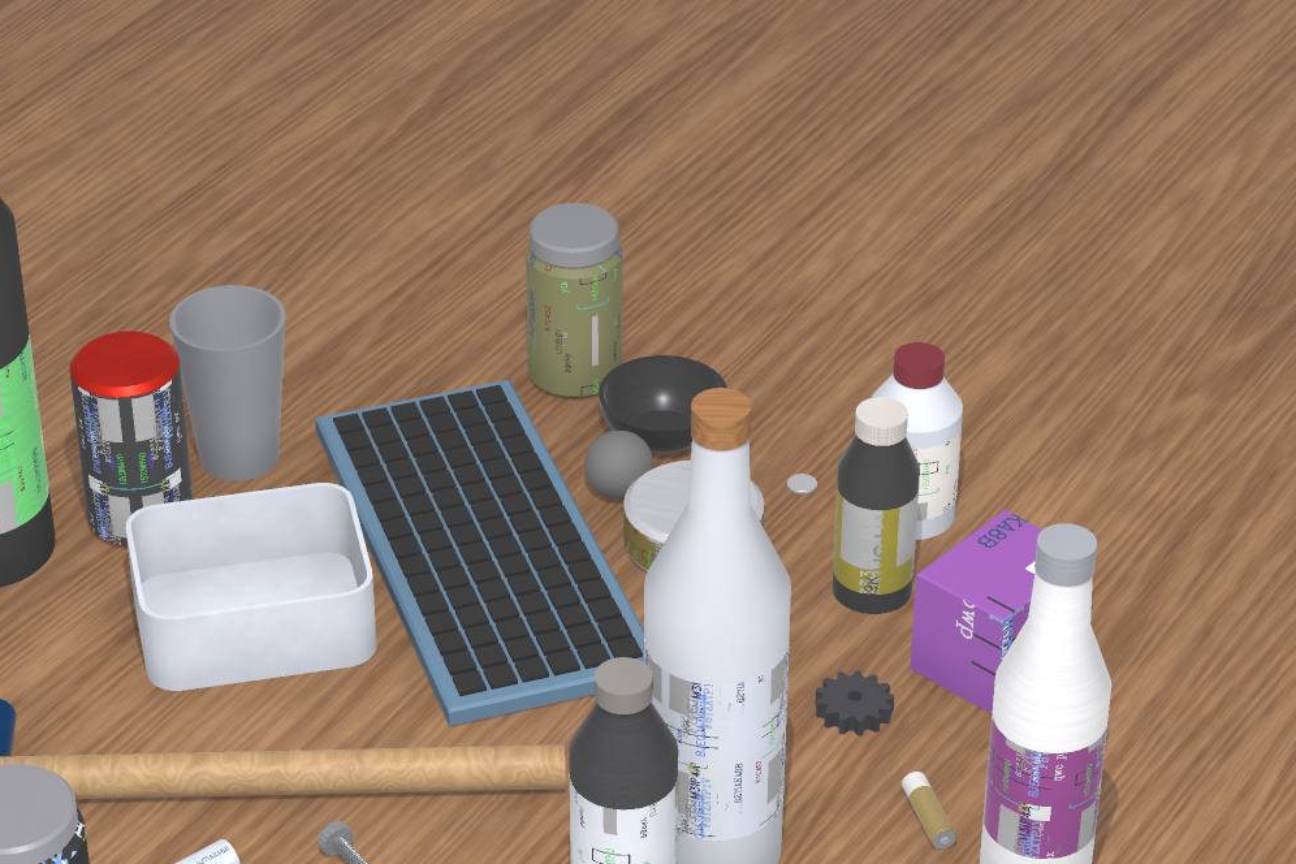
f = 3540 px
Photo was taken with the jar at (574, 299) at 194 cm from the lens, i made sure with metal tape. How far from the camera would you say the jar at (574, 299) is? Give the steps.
Distance = 194.0 cm (your figure)
So the depth is 194.0 cm.
